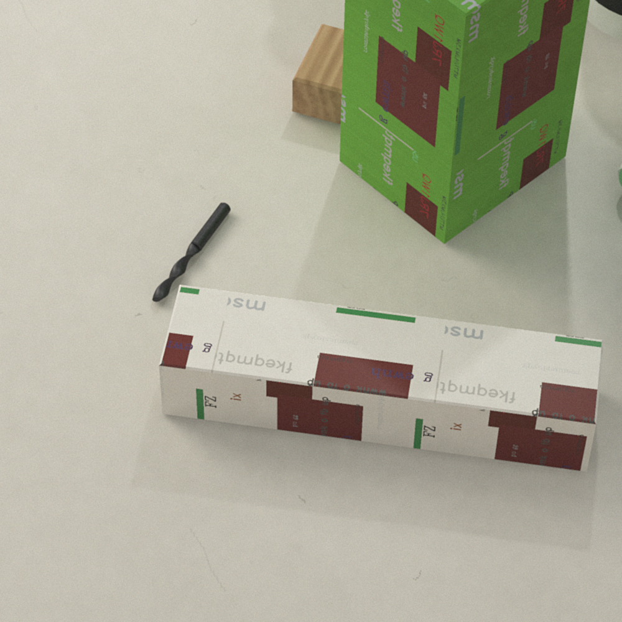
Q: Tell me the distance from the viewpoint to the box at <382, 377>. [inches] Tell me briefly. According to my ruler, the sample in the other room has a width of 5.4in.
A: Around 32.5in.
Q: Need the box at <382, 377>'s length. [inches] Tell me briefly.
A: Around 6.8in, longest side.
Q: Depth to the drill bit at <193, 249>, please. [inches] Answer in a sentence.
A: The depth is 35.7in.
